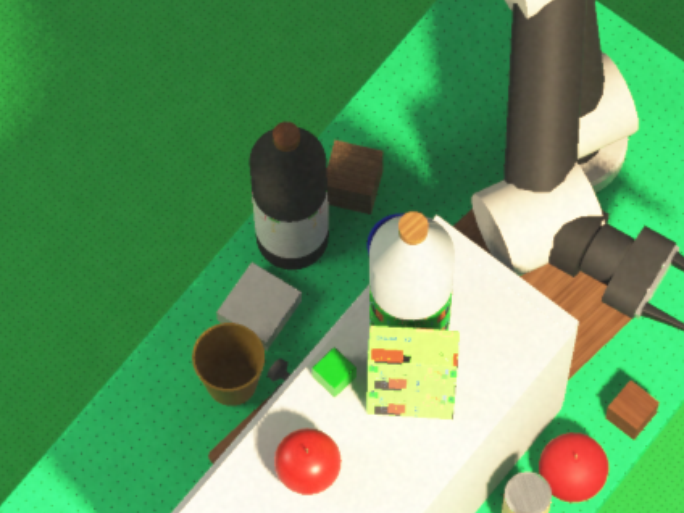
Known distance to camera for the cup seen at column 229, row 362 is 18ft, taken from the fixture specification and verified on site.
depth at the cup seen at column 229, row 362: 18ft
